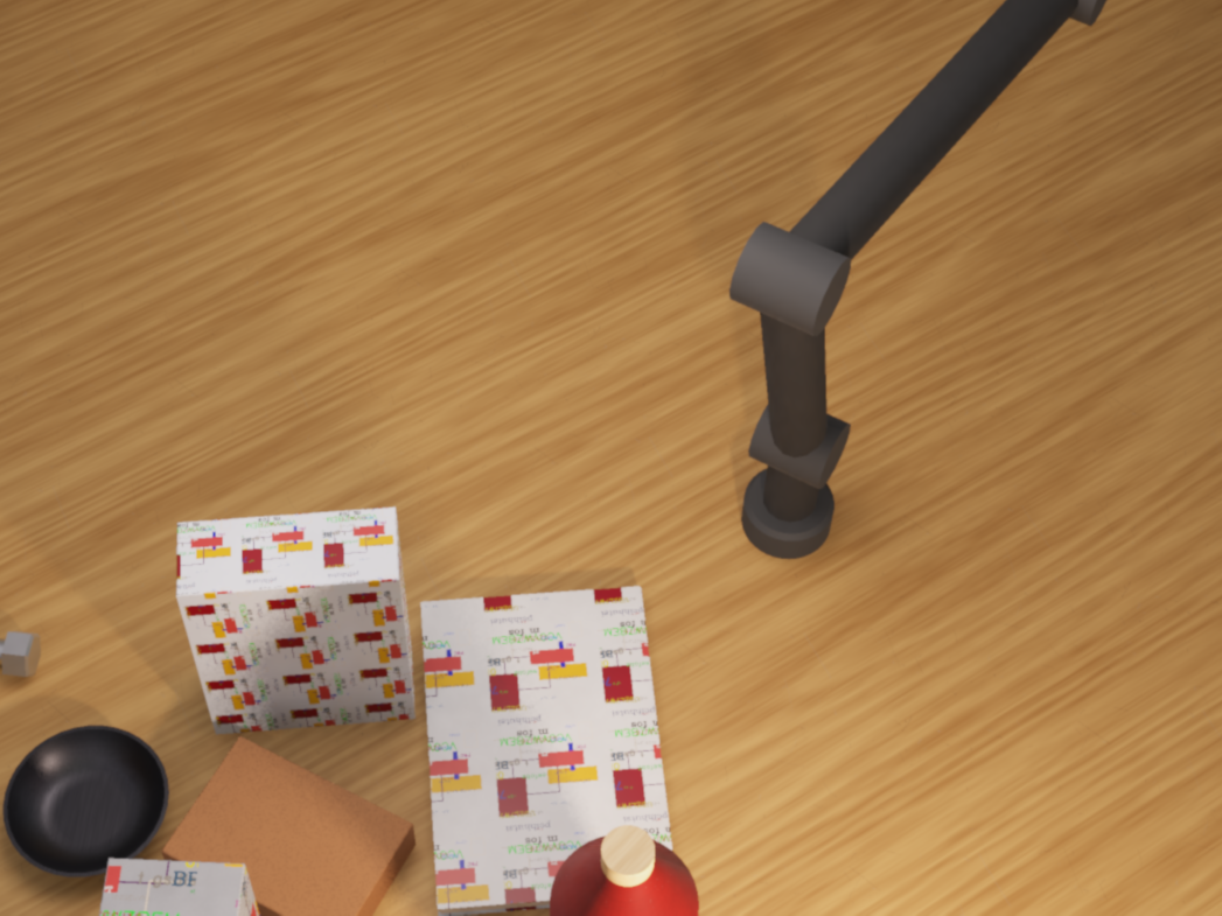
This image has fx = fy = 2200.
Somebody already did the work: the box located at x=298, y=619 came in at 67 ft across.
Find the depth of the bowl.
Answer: 5.1 ft.
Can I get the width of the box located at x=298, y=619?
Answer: Roughly 0.5 ft. The 67 ft figure must have the wrong number or unit.
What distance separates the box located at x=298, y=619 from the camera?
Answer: 4.8 ft.
